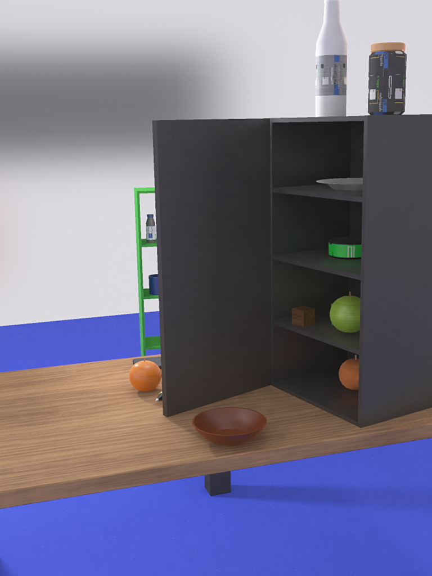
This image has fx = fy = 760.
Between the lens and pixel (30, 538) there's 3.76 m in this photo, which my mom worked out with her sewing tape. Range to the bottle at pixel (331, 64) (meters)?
1.93
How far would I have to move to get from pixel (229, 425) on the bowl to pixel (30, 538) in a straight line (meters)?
2.27
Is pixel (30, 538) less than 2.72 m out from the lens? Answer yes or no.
No
